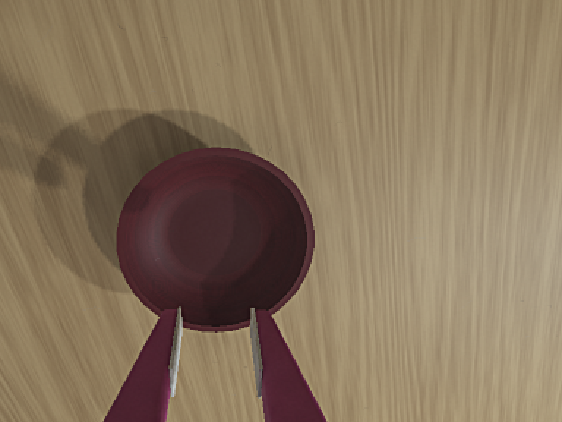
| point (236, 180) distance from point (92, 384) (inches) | 5 |
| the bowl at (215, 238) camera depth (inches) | 7 |
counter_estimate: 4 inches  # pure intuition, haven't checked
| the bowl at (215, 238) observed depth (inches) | 7 |
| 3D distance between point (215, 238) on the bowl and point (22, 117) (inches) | 4 |
